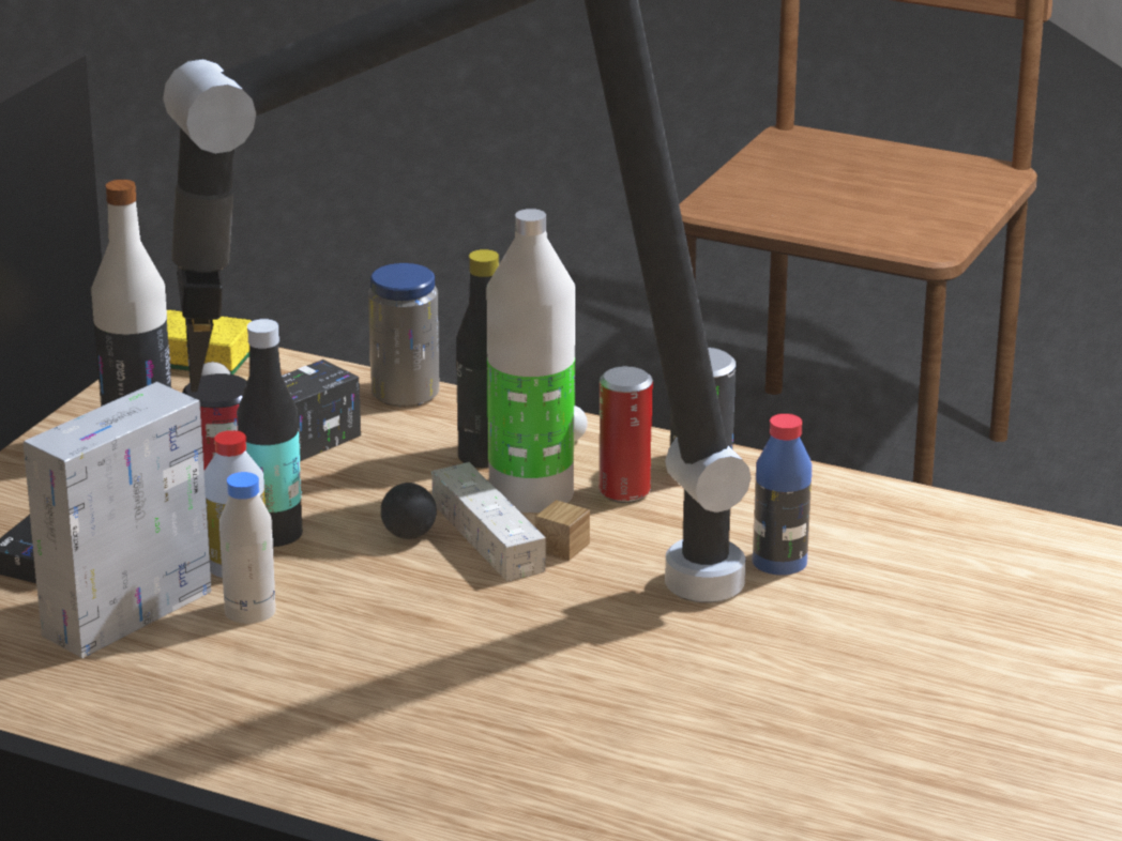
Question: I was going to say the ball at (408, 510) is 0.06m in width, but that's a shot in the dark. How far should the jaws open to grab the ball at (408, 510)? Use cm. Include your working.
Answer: Depth ≈ 278.9 cm
Edge pixels: (380, 510), (436, 510)
Span in pixels = 436 - 380 = 56 px
Focal length ≈ 2800 px
True span = depth * span in pixels / focal length = 278.9 * 56 / 2800 = 5.6 cm
